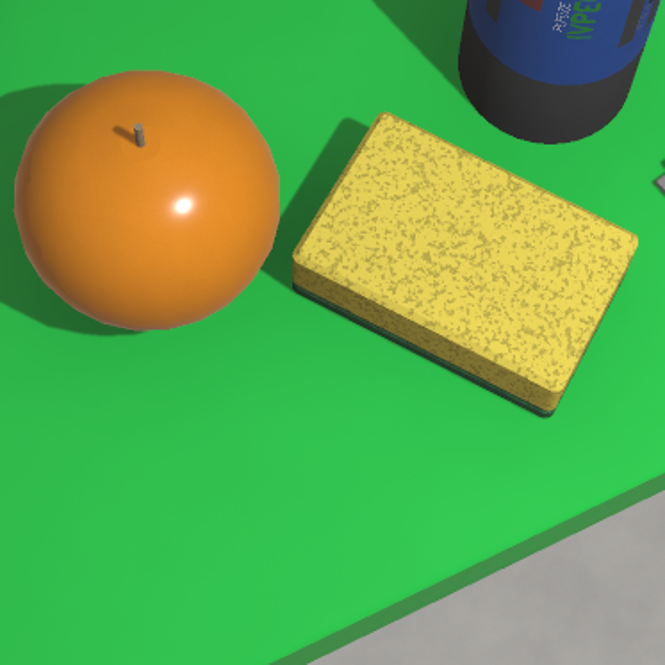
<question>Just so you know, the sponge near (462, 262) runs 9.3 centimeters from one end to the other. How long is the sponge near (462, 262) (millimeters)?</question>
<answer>From what you told me, 93 mm.</answer>
